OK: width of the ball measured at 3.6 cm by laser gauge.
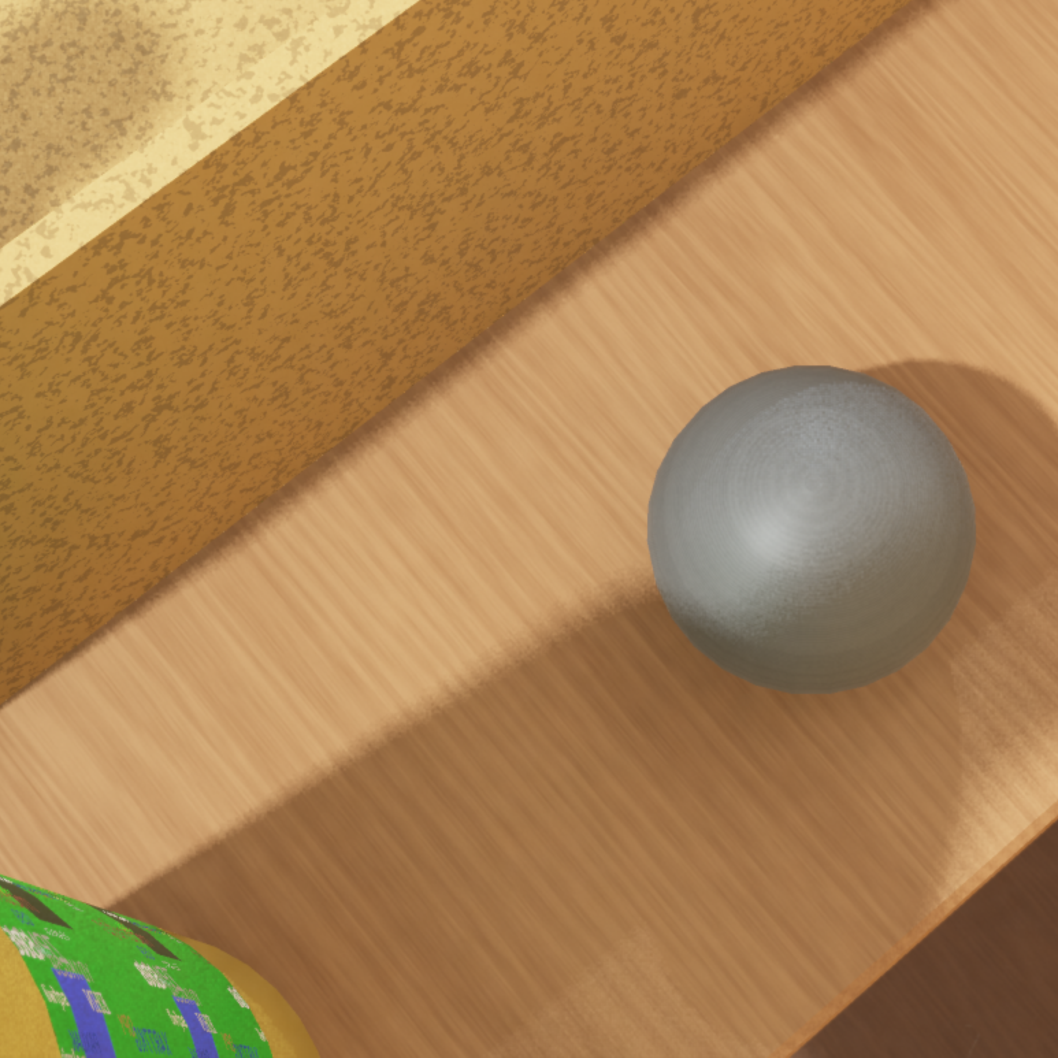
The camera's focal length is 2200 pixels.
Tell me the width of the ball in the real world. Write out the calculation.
True size = 3.6 cm, as given
There's nothing to calculate: the width is 3.6 cm.
